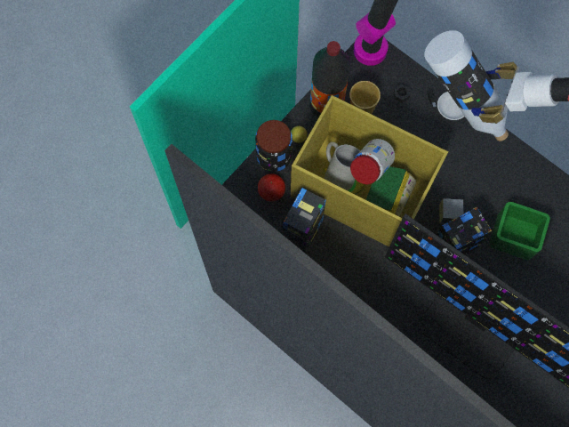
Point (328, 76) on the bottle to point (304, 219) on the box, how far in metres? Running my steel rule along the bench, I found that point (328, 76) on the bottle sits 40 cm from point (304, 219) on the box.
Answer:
0.4
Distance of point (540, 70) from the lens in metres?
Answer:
3.86
